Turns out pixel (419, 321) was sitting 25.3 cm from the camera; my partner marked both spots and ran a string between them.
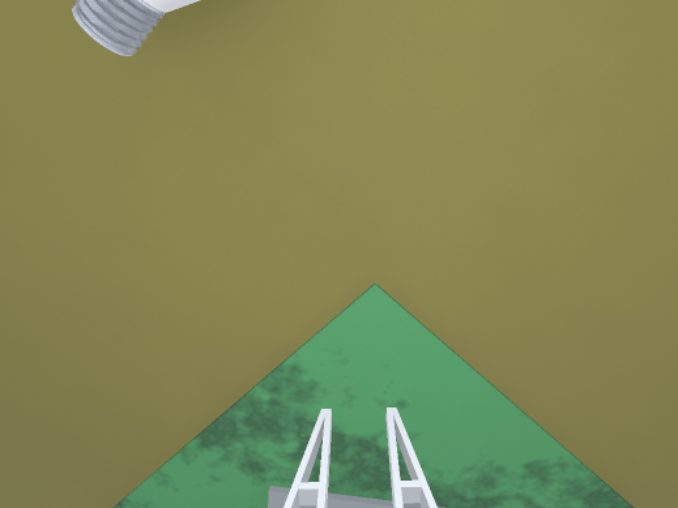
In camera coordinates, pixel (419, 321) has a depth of 25.3 cm.
